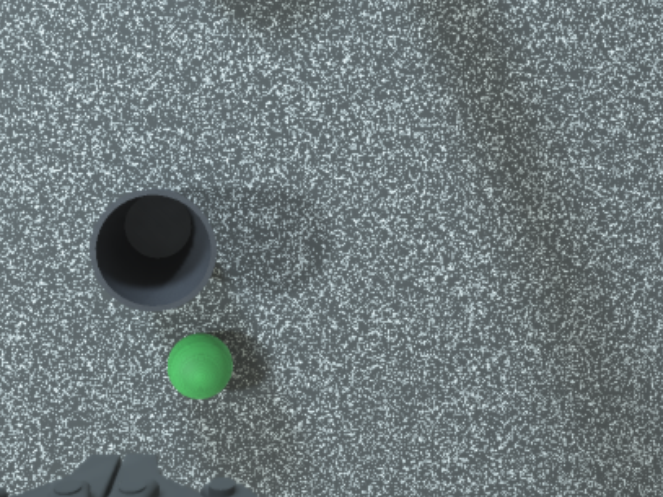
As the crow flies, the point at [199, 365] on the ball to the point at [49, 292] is 104 mm.
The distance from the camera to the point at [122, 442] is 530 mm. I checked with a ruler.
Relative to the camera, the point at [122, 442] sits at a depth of 530 mm.
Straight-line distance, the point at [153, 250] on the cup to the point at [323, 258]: 105 mm.
